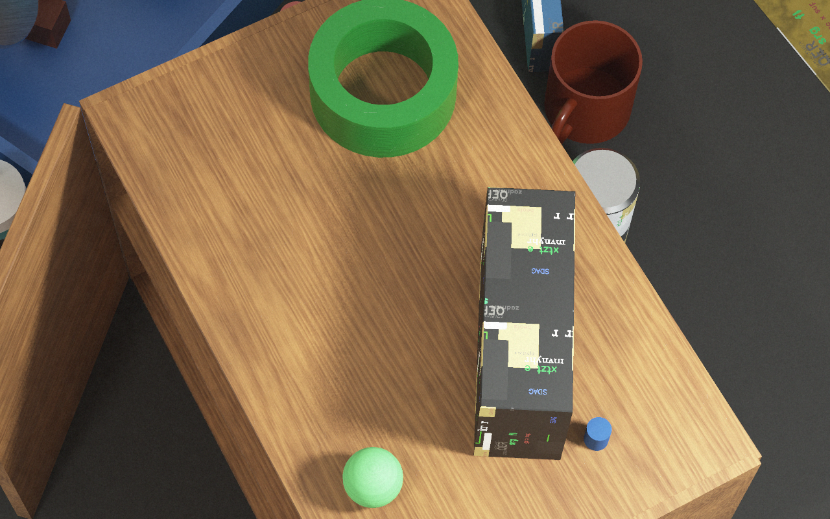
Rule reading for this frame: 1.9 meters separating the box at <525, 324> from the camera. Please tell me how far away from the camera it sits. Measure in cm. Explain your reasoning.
Distance from the camera ≈ 190.0 cm (as stated)
There's nothing to calculate: the depth is 190.0 cm.
